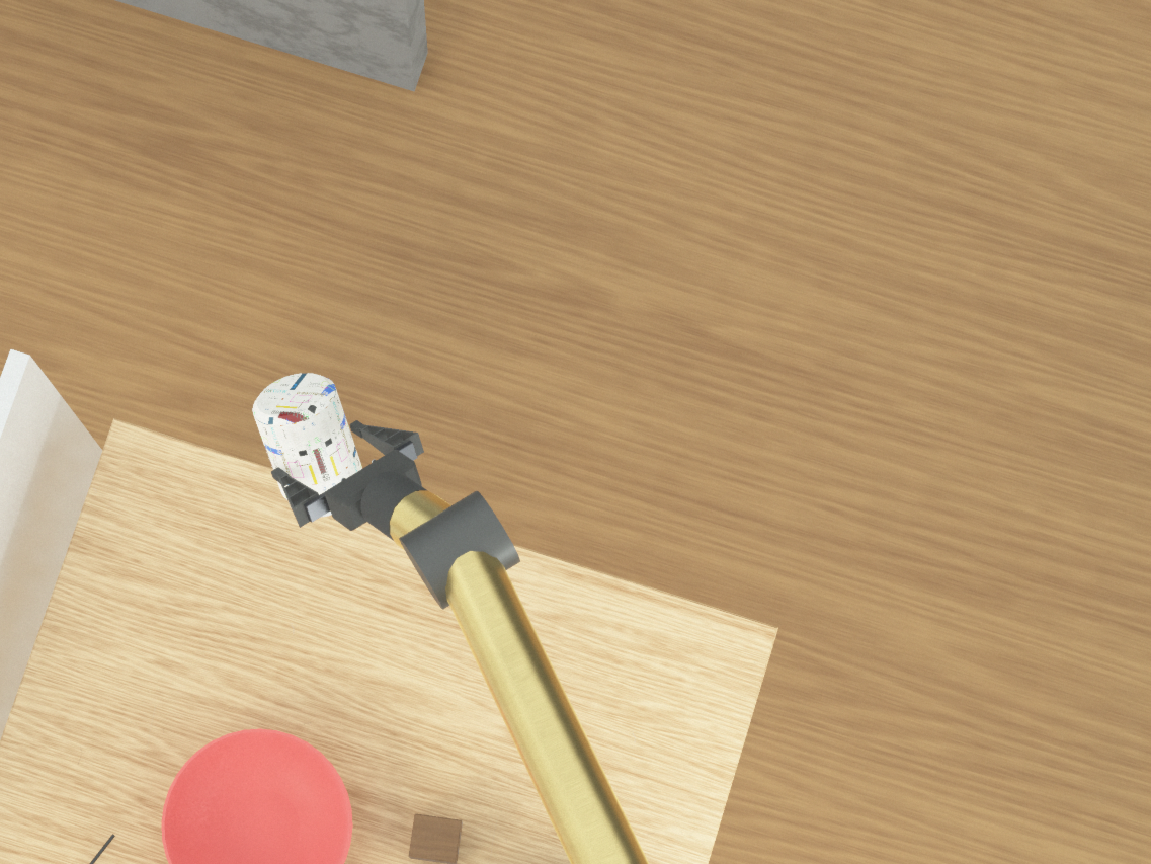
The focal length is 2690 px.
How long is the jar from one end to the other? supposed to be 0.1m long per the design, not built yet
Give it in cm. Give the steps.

Depth ≈ 250.8 cm
Opposite edges: (286, 377), (324, 492)
Span in pixels = √((324 − 286)² + (492 − 377)²) = 121 px
True span = depth × span in pixels / focal length = 250.8 × 121 / 2690 = 11.3 cm
